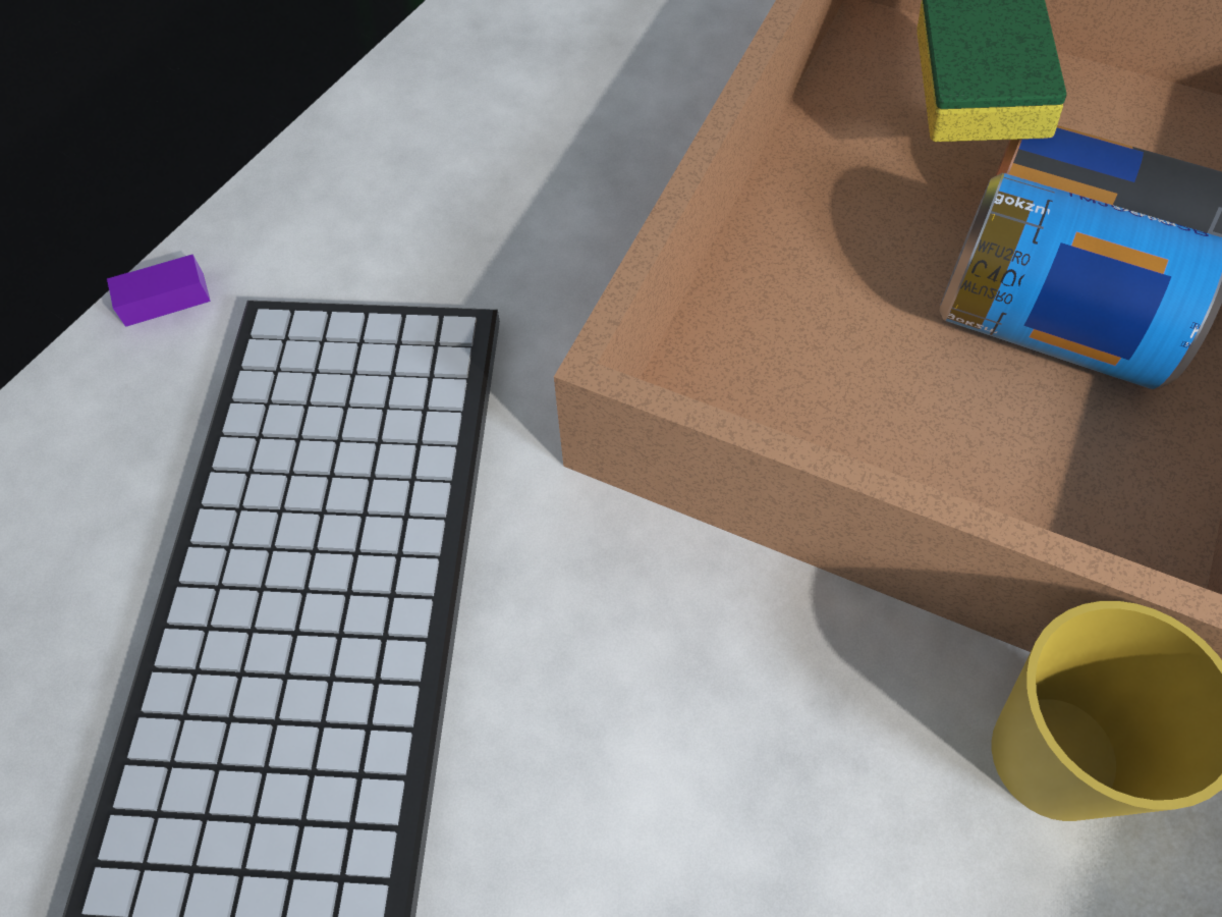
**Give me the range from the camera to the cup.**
Around 413 mm.

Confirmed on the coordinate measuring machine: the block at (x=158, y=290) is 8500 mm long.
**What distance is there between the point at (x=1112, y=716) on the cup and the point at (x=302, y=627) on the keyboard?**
roughly 334 mm

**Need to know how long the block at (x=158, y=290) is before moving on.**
It looks closer to 47 mm, so I'd double-check that 8500 mm.

